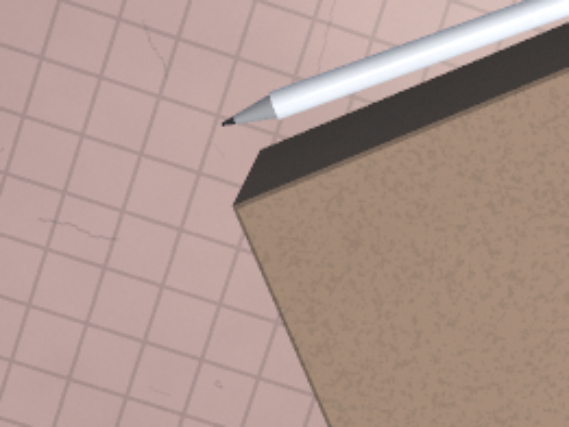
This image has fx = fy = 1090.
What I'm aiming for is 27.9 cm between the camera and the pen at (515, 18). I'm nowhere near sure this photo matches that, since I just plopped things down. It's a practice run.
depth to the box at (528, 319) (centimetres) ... 19.9
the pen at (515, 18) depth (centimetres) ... 25.6
